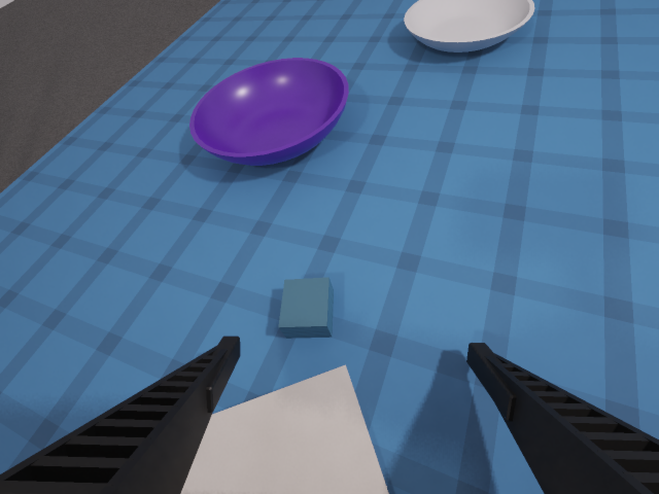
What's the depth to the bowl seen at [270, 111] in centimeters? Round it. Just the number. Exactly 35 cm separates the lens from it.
35
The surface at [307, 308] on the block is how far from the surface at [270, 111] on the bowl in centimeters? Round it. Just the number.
23
